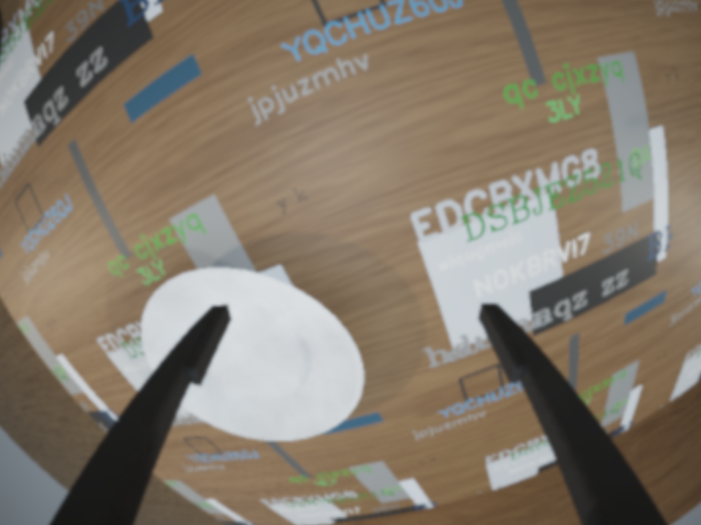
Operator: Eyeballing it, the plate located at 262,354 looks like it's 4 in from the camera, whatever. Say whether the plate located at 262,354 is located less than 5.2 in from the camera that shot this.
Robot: no
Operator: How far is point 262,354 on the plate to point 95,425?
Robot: 84.5 in
